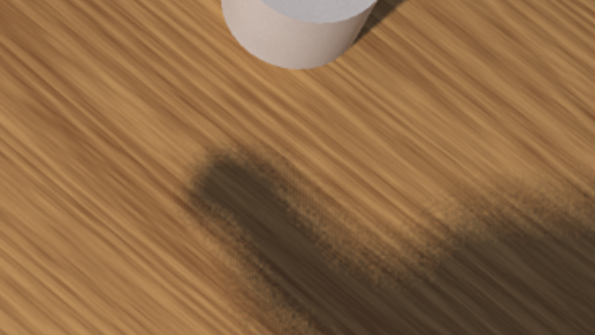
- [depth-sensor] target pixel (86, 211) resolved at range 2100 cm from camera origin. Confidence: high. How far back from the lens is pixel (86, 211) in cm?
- I think there's been a mix-up: it looks like 19 cm, not 2100 cm.
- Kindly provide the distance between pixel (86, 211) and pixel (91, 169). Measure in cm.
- Roughly 1 cm.
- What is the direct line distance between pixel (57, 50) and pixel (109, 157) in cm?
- Roughly 3 cm.
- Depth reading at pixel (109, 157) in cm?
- Roughly 20 cm.
